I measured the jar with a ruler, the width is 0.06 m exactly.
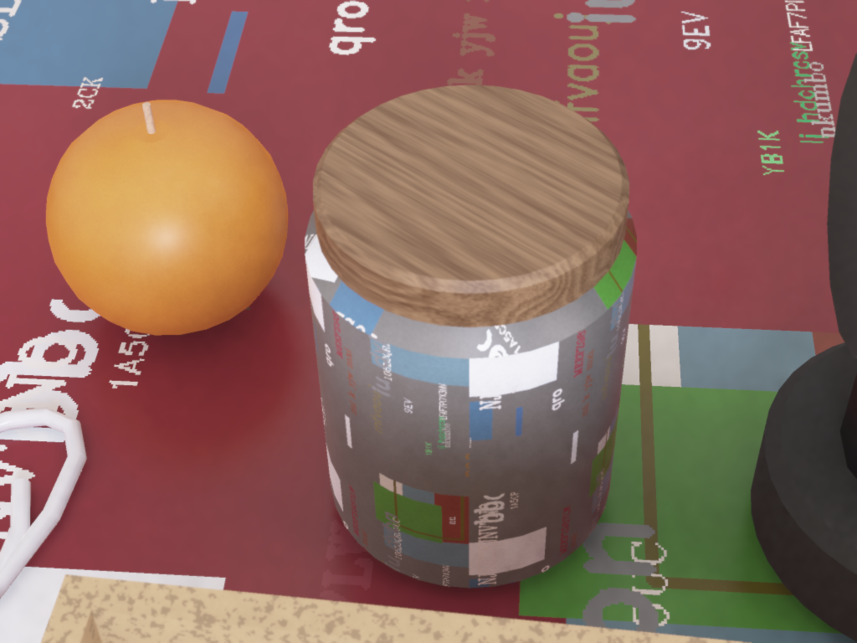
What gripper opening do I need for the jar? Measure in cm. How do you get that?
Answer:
Real size = 6.0 cm, as given
No estimate is needed, so the answer is 6.0 cm.
